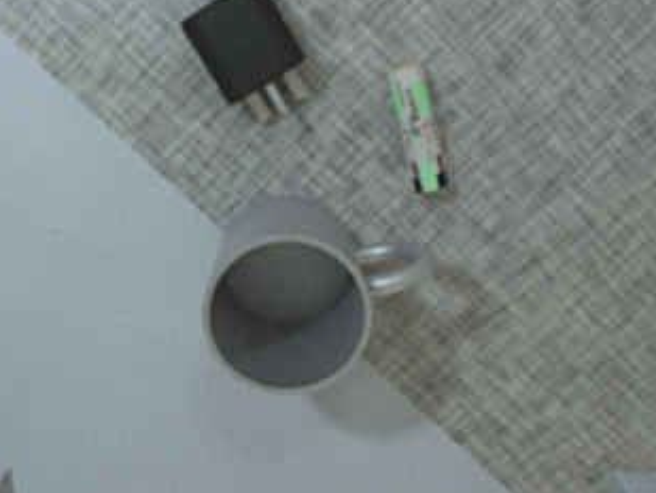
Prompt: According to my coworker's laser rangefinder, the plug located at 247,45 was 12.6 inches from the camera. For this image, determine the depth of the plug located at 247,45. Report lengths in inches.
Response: 12.6

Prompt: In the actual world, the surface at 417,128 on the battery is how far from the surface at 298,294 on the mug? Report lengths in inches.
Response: 4

